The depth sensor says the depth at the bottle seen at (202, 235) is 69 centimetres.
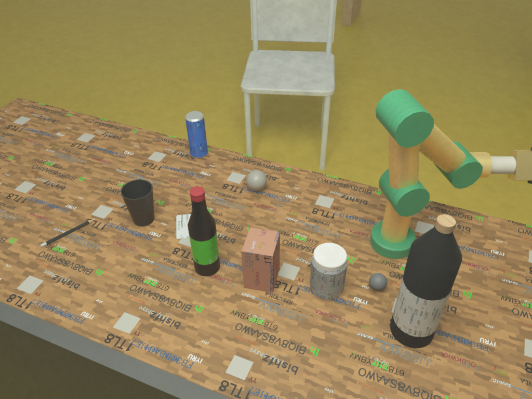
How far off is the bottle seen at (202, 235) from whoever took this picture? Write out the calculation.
Distance ≈ 69.0 cm (as stated)
Answer: 69.0 cm
